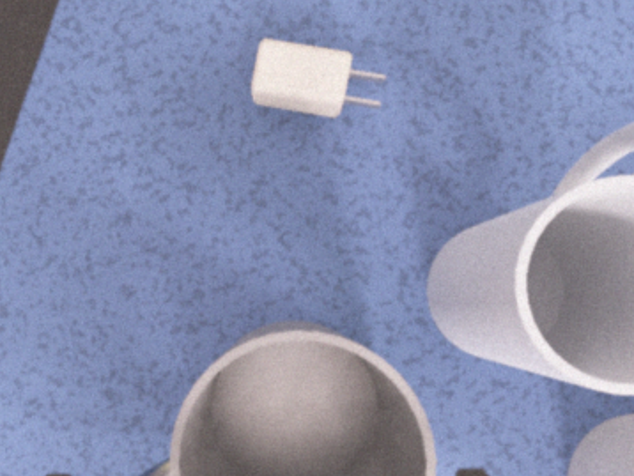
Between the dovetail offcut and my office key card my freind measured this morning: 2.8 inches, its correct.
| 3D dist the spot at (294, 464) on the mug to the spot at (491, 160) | 6.9 inches |
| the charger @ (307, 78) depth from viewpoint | 11.4 inches |
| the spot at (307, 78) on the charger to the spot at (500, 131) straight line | 3.9 inches |
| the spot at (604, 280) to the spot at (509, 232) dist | 3.1 inches |
